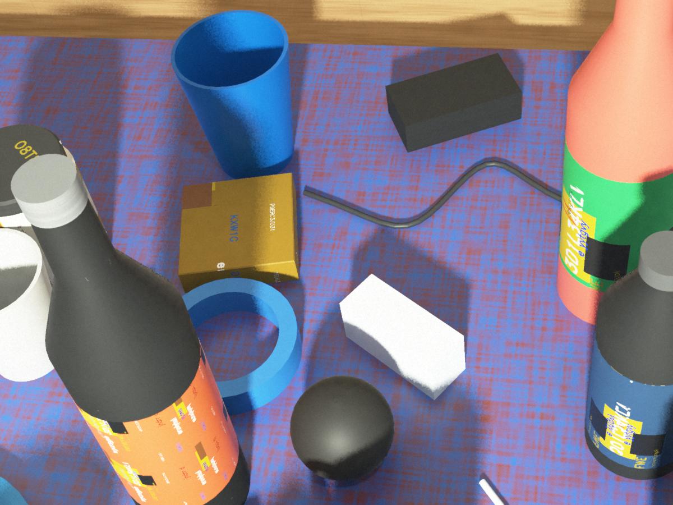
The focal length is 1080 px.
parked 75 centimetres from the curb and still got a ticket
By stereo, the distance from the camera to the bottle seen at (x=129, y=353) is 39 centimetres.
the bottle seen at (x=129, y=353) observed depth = 39 centimetres
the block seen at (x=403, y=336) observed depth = 52 centimetres
